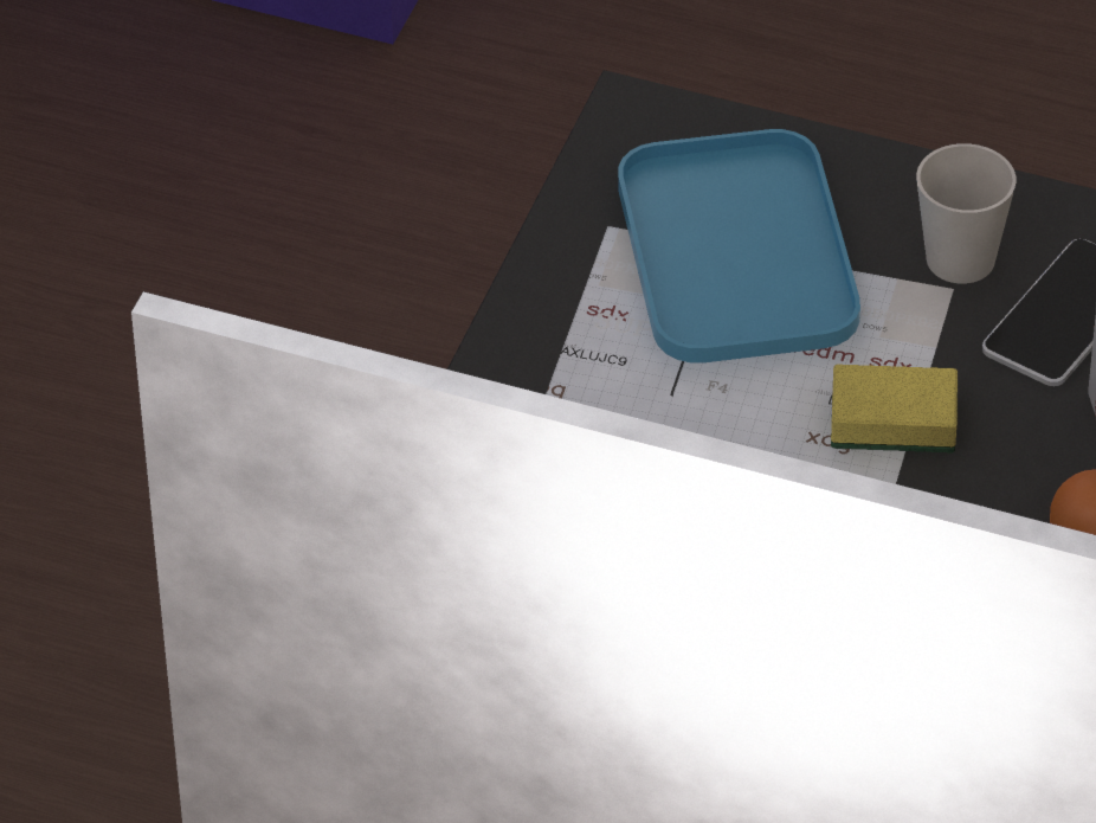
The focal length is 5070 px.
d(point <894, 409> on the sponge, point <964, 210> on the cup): 0.18 m
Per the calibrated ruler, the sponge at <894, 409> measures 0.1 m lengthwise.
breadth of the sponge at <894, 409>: 0.07 m
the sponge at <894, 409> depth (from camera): 4.08 m
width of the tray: 0.18 m
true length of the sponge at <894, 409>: 0.1 m
